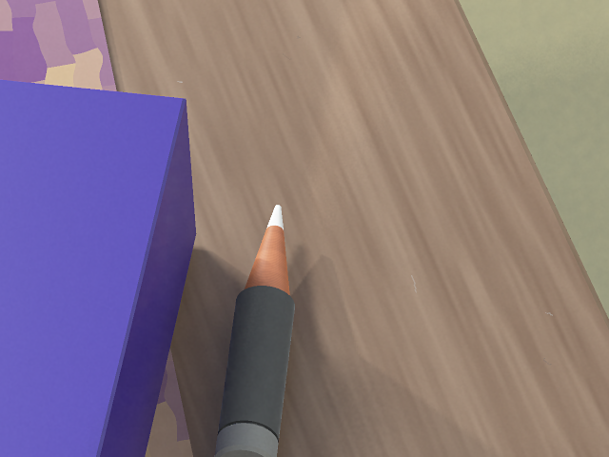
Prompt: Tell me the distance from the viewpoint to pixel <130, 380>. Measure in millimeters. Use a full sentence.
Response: Seen from the camera, pixel <130, 380> lies at a depth of 893 mm.

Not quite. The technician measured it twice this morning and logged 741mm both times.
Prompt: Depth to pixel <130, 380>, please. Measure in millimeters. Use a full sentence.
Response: The camera is separated from pixel <130, 380> by 741 mm.

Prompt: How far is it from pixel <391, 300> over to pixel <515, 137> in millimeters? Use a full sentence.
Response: From pixel <391, 300> to pixel <515, 137> it is 59 mm.

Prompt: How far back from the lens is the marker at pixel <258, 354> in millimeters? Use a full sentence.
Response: Relative to the camera, the marker at pixel <258, 354> sits at a depth of 775 mm.

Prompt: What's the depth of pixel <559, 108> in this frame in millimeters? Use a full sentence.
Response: The camera is separated from pixel <559, 108> by 1883 mm.

